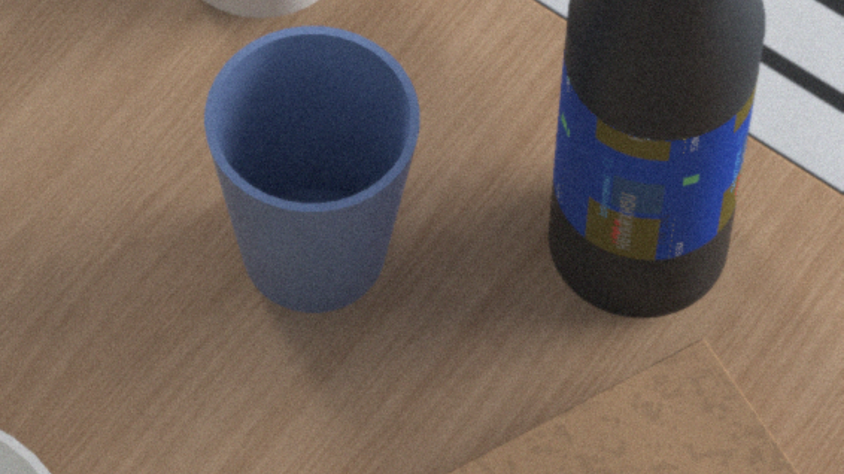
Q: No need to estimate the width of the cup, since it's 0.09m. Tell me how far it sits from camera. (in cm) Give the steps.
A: True span = 9.0 cm (from the question)
Endpoints: (224, 194), (416, 137)
Span in pixels = sqrt((416 - 224)^2 + (194 - 137)^2) = 200 px
Focal length: about 3880 px
Depth = focal length * true span / span in pixels = 3880 * 9.0 / 200 = 174.6 cm
